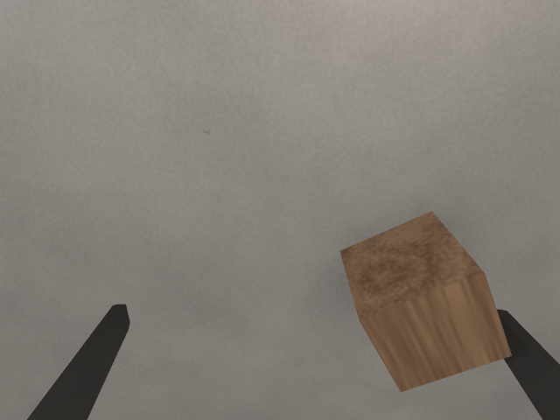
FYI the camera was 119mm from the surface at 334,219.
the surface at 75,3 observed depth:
90mm.
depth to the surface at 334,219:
119mm.
